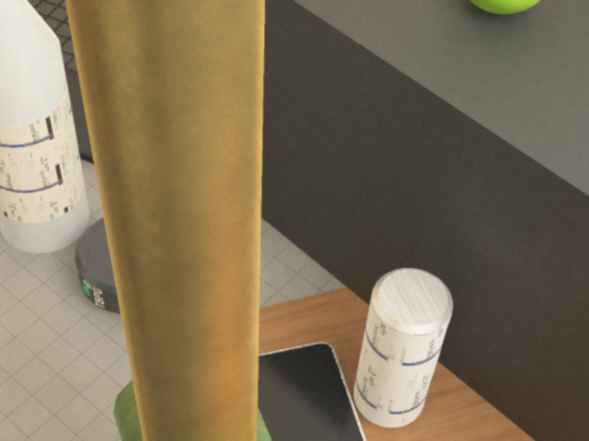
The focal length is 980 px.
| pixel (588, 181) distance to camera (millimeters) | 560 |
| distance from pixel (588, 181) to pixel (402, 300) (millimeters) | 145 |
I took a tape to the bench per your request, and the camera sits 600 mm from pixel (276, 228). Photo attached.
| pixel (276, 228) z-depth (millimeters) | 600 |
